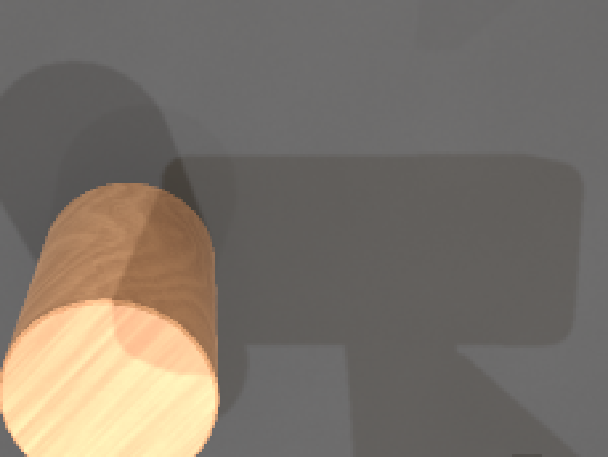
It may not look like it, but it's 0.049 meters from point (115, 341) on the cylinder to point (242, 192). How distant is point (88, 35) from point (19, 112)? 0.018 meters
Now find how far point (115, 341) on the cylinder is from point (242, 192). 0.049 meters
